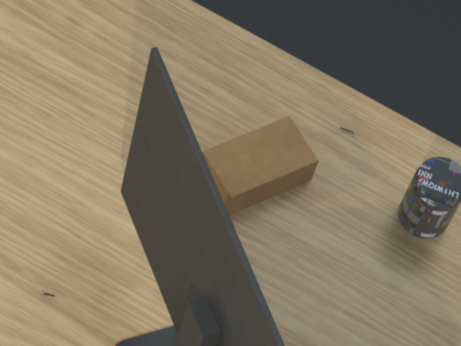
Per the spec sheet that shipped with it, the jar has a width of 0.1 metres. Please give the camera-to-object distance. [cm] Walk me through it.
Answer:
Real span ≈ 10.0 cm, as given
Edges: (408, 185), (456, 209)
Span in the image = √((456 − 408)² + (209 − 185)²) = 54 px
Focal length ≈ 1830 px
Depth = focal length × real span / span in the image = 1830 × 10.0 / 54 = 338.9 cm
